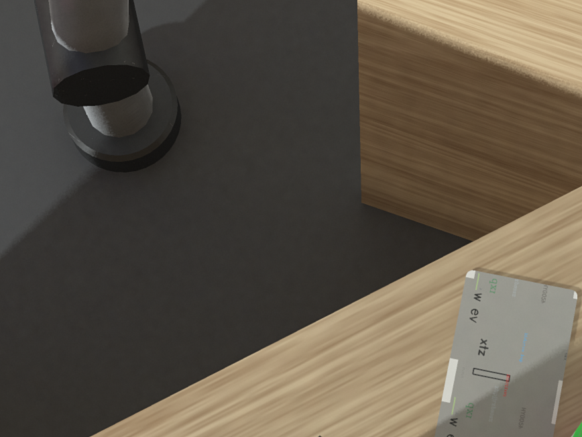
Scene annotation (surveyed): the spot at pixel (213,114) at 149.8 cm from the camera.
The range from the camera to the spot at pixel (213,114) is 149.8 cm.
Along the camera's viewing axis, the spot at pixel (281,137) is 148.8 cm out.
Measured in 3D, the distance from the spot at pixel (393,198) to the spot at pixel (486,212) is 9.5 cm.
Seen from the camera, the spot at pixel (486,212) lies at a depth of 135.7 cm.
